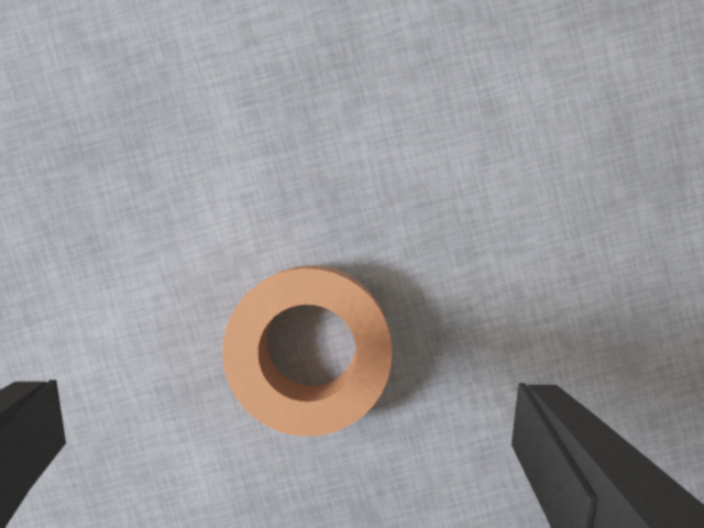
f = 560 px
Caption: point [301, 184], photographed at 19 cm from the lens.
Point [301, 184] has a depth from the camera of 19 cm.
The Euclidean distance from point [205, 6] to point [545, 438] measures 16.8 cm.
